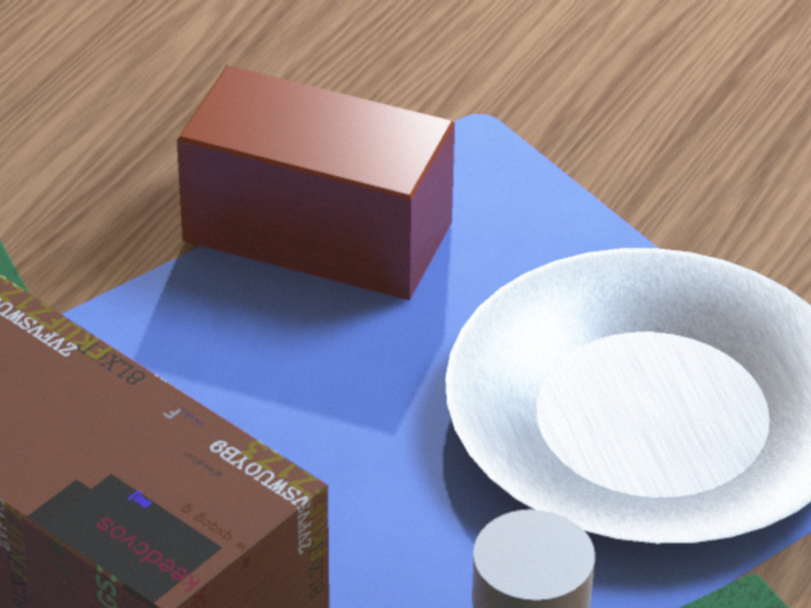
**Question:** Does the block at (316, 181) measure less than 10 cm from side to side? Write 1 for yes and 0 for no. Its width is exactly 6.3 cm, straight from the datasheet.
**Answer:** 1.

